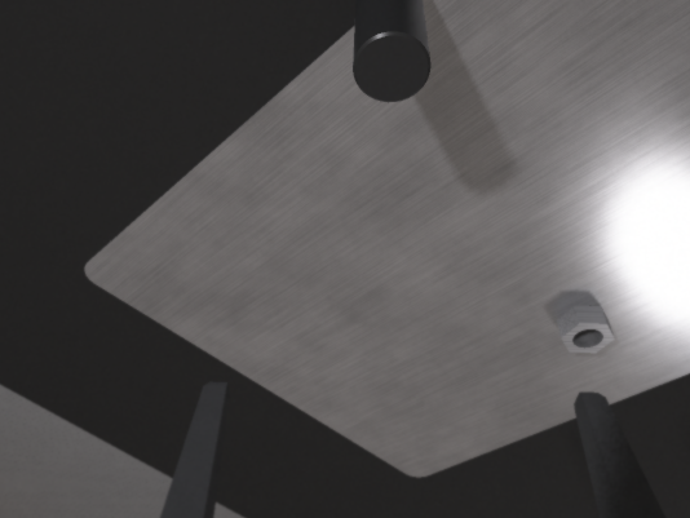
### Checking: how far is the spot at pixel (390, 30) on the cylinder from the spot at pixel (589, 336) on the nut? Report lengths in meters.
0.319 m

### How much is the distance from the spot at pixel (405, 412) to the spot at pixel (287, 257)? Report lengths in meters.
0.204 m

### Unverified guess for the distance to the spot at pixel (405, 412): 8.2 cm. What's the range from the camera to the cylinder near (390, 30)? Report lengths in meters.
0.26 m

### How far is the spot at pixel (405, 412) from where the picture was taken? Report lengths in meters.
0.586 m

